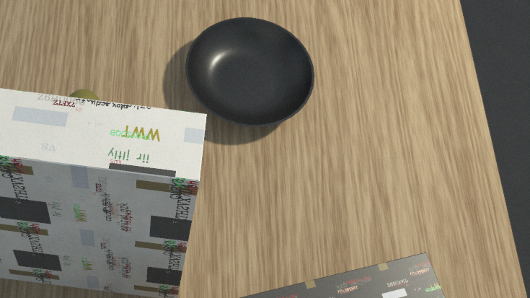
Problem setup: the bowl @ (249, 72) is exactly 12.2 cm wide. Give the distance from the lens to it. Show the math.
True size = 12.2 cm, as given
Edge pixels: (185, 72), (314, 72)
Size in the image = 314 - 185 = 129 px
Focal length: about 780 px
Distance = focal length * true size / size in the image = 780 * 12.2 / 129 = 73.8 cm
